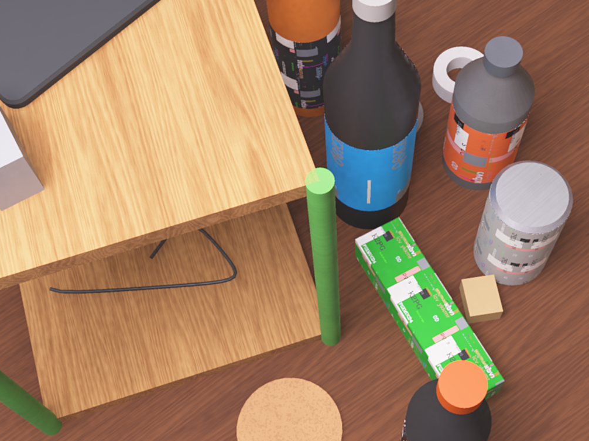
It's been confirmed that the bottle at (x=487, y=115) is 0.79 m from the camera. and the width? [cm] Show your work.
Distance = 79.0 cm (given)
Edge pixels: (451, 101), (525, 124)
Span in the image = √((525 − 451)² + (124 − 101)²) = 77 px
Focal length ≈ 930 px
True span = distance × span in the image ÷ focal length = 79.0 × 77 ÷ 930 = 6.5 cm
